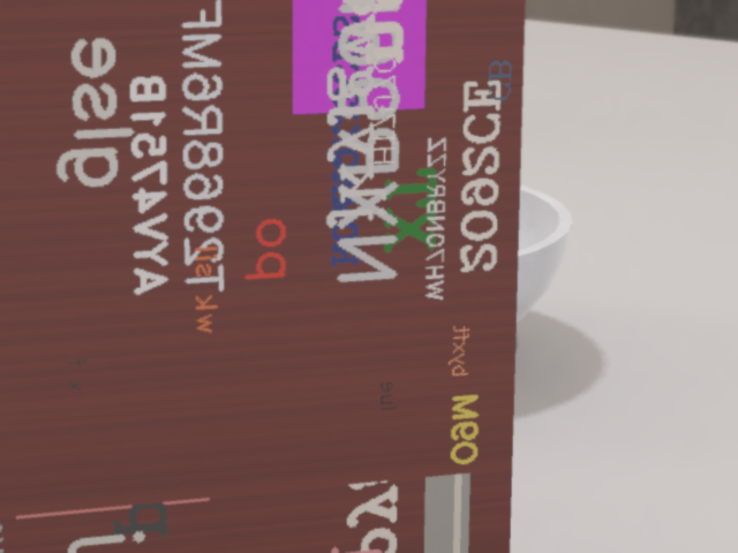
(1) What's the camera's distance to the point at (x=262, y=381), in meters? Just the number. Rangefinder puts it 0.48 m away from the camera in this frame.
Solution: 0.48
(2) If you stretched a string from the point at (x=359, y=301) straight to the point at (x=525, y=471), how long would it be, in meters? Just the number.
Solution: 0.181
